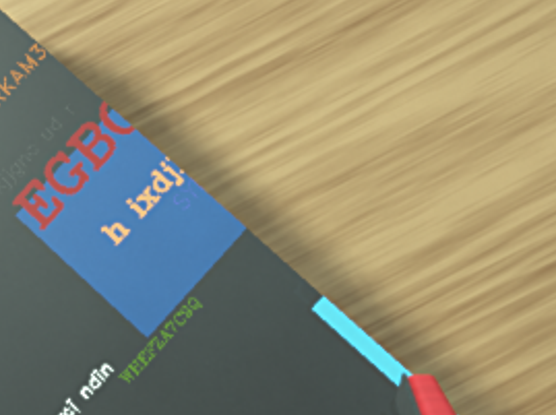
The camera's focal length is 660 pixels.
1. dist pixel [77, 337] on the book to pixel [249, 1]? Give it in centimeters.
12.7 cm
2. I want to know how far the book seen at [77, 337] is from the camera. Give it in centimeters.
18.2 cm
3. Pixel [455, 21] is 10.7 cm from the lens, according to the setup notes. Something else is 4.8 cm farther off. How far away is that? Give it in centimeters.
15.5 cm
